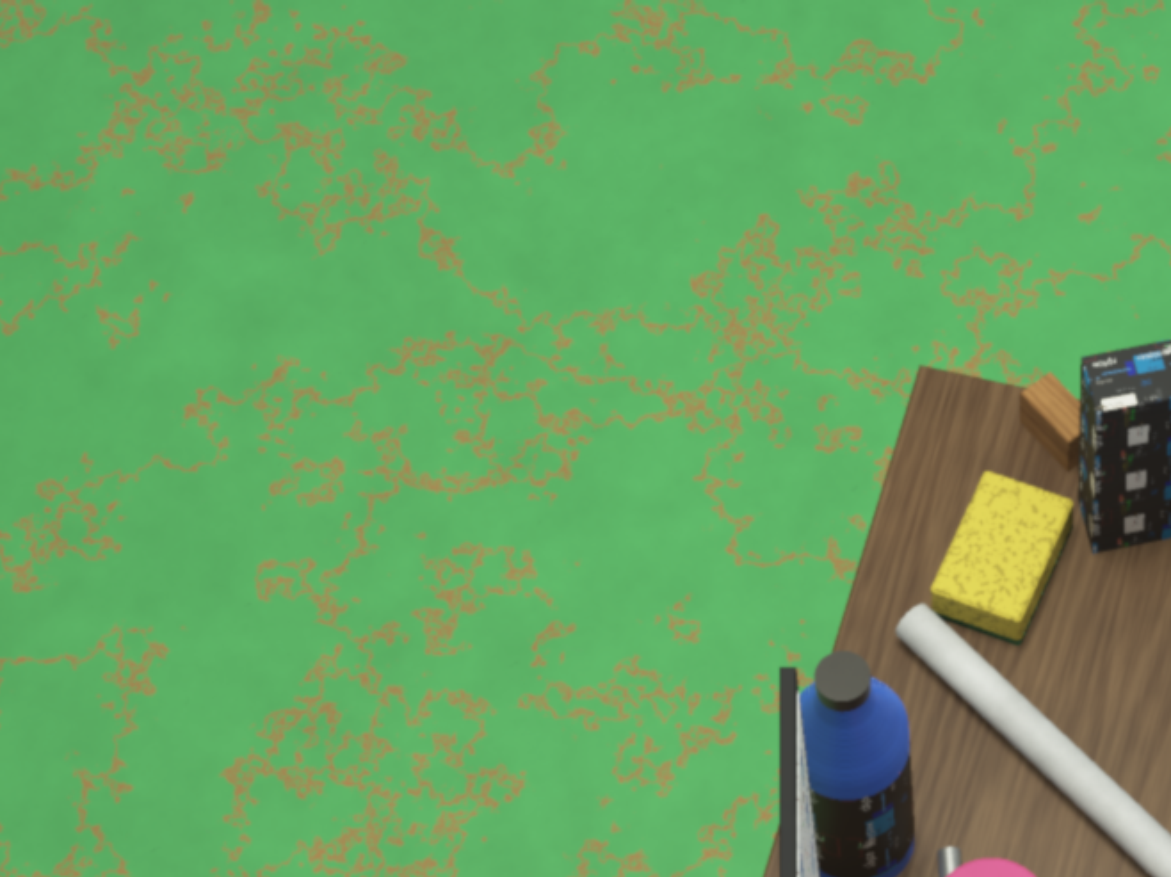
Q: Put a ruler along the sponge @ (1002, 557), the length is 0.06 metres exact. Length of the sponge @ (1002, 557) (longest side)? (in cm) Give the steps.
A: True span: about 6.0 cm (as stated)
There's nothing to calculate: the length is 6.0 cm.
